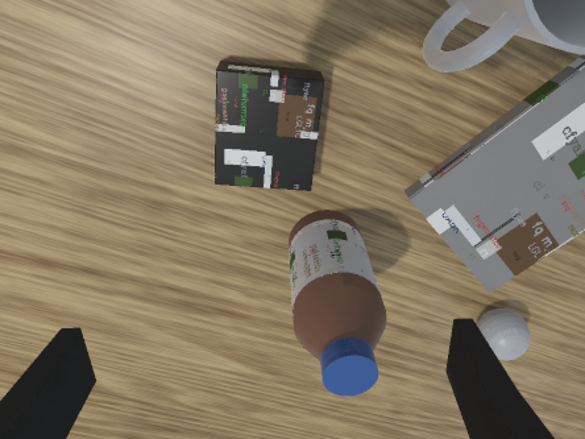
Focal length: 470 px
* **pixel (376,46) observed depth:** 0.297 m.
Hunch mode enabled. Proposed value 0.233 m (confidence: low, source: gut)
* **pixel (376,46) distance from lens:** 0.297 m.
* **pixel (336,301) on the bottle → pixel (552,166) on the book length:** 0.191 m.
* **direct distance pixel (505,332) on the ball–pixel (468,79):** 0.202 m.
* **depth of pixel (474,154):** 0.32 m.
